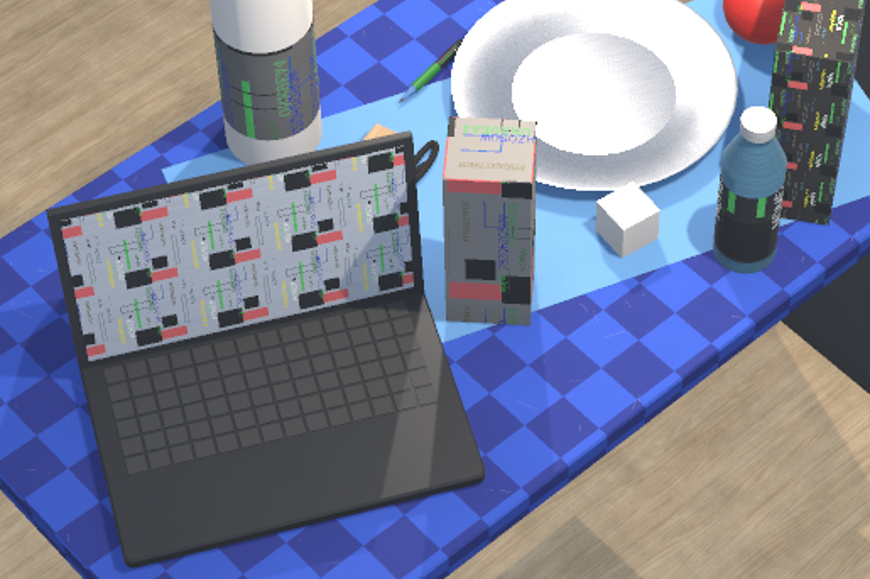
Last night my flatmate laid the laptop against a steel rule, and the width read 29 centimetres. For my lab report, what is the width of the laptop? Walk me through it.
True span ≈ 29.0 cm (as stated)
No estimate is needed, so the answer is 29.0 cm.
